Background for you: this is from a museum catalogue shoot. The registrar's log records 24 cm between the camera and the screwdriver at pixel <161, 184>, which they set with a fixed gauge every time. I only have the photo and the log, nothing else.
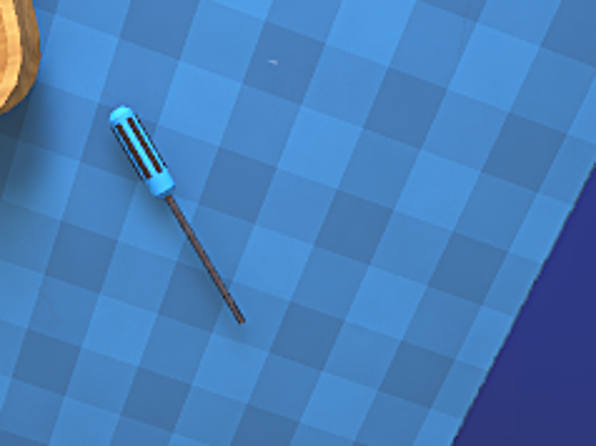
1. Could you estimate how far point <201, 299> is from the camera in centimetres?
The depth is 25.8 cm.
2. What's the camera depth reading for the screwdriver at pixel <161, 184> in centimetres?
The depth is 24 cm.
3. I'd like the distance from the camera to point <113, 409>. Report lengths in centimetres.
26.4 cm from the camera.
